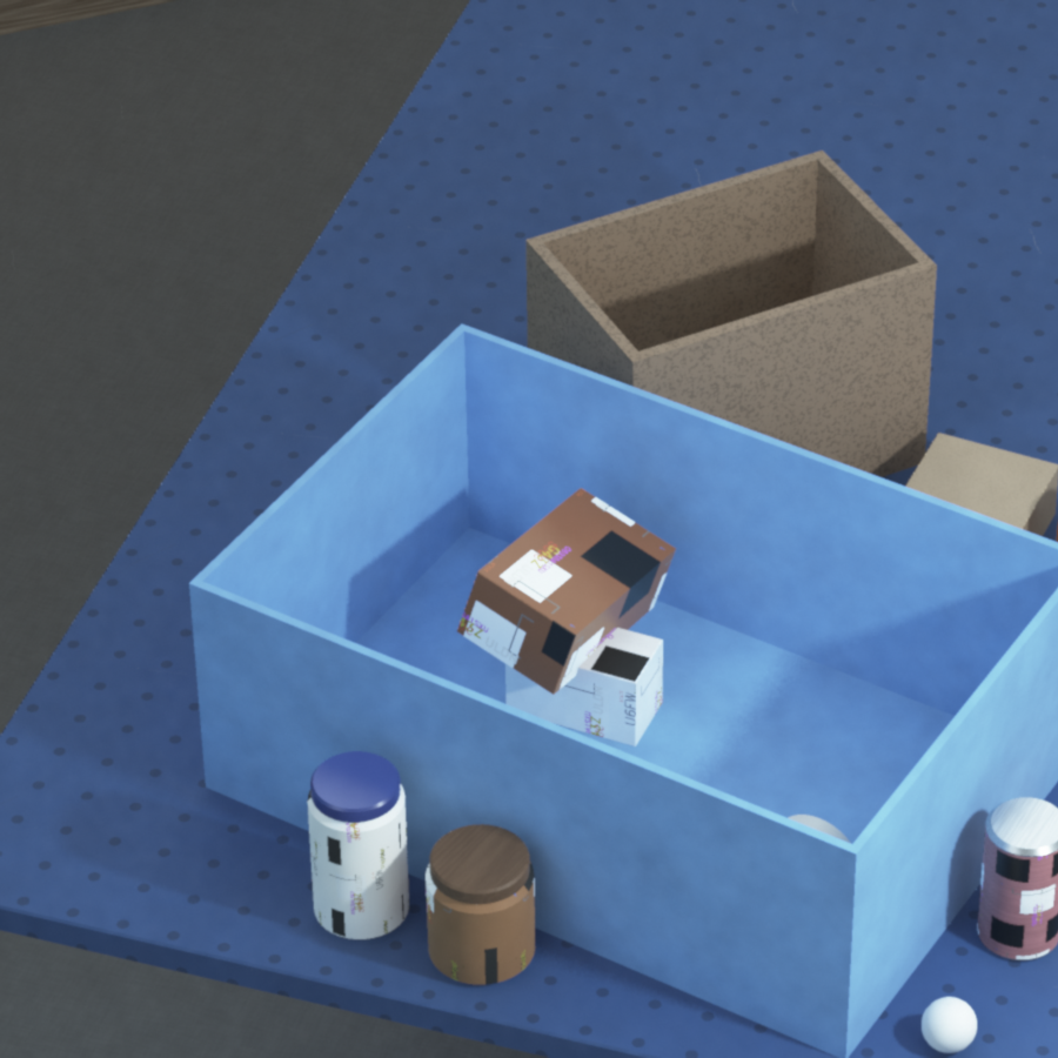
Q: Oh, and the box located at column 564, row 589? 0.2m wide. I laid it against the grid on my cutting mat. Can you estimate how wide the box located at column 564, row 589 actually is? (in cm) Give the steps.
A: Actual size ≈ 20.0 cm (from the question)
No estimate is needed, so the answer is 20.0 cm.
